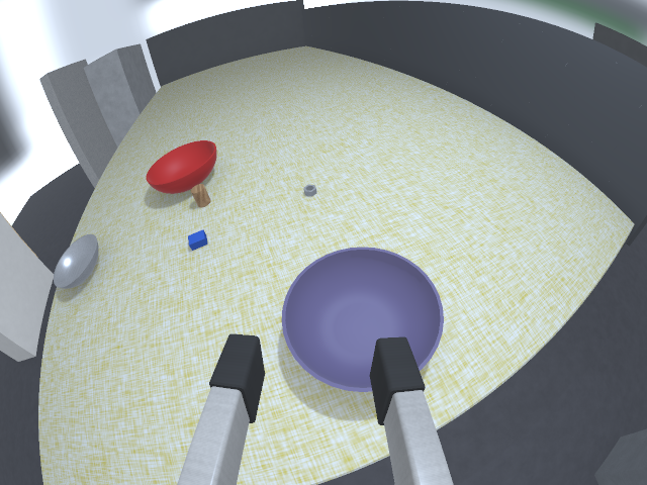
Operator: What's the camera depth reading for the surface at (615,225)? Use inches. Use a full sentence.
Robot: The scene depth at the surface at (615,225) is 10.8 inches.
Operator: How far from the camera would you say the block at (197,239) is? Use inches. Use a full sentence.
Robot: Along the camera's viewing axis, the block at (197,239) is 12.3 inches out.
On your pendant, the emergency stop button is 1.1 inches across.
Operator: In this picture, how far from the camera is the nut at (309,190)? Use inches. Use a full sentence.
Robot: The camera is separated from the nut at (309,190) by 14.8 inches.
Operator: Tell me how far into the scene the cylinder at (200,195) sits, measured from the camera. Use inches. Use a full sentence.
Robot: The z-distance from the camera to the cylinder at (200,195) is 14.2 inches.
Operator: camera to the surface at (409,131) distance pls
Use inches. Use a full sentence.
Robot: The surface at (409,131) has a depth from the camera of 19 inches.
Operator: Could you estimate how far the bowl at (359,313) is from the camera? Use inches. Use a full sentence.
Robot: Seen from the camera, the bowl at (359,313) lies at a depth of 9.5 inches.
